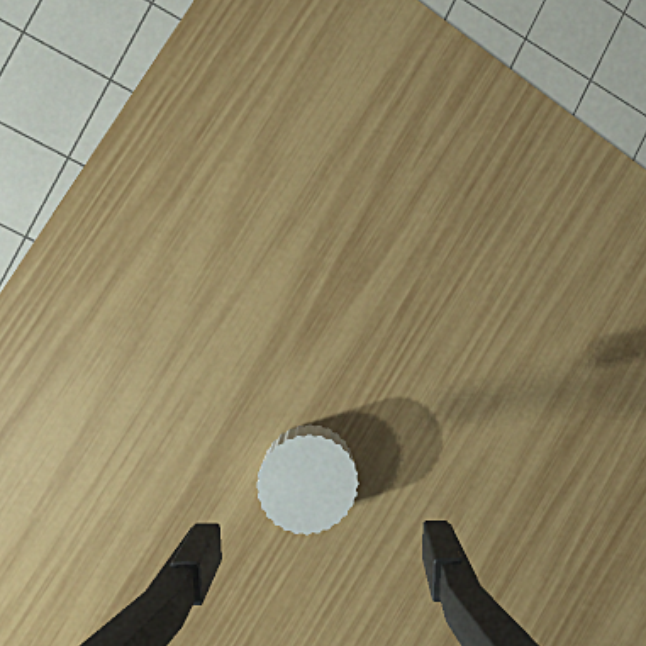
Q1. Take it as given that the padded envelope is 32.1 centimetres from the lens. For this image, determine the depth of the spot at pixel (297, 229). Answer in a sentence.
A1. The spot at pixel (297, 229) has a depth from the camera of 22.4 centimetres.

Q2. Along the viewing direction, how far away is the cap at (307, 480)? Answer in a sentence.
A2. The z-distance from the camera to the cap at (307, 480) is 19.9 centimetres.

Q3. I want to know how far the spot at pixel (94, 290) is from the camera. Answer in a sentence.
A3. In camera coordinates, the spot at pixel (94, 290) has a depth of 22.2 centimetres.

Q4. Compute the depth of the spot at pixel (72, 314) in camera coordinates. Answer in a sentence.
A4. Relative to the camera, the spot at pixel (72, 314) sits at a depth of 22.2 centimetres.

